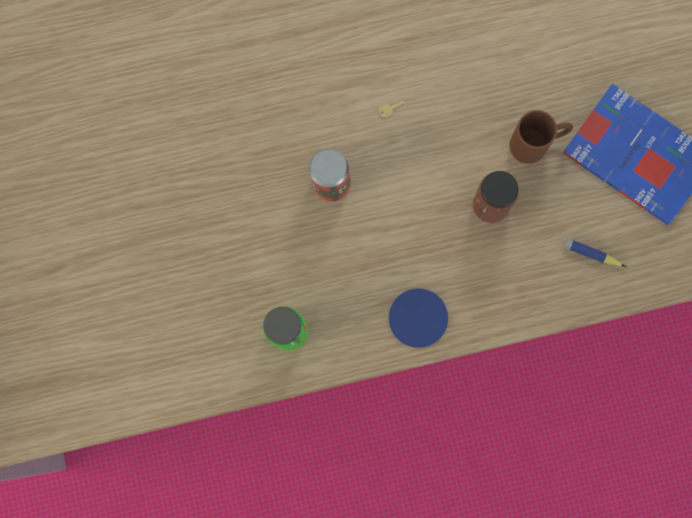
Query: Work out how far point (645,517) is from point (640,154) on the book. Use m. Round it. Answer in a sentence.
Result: The direct distance between point (640,154) on the book and point (645,517) works out to 1.2 m.
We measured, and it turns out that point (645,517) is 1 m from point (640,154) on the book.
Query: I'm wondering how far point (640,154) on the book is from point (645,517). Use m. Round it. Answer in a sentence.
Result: Taking depth into account, point (640,154) on the book and point (645,517) are 1 m apart.
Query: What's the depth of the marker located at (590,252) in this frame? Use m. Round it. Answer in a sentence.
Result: The camera is separated from the marker located at (590,252) by 1.5 m.
